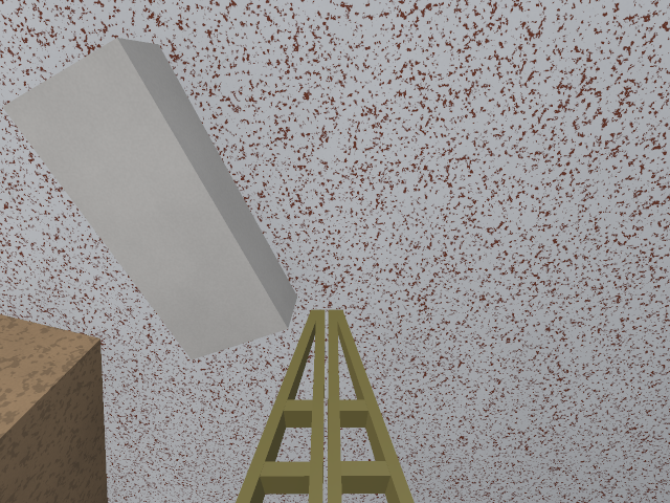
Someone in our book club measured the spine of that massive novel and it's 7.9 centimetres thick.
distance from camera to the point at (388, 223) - 13.2 centimetres
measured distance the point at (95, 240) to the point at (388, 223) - 11.5 centimetres
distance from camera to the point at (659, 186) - 12 centimetres
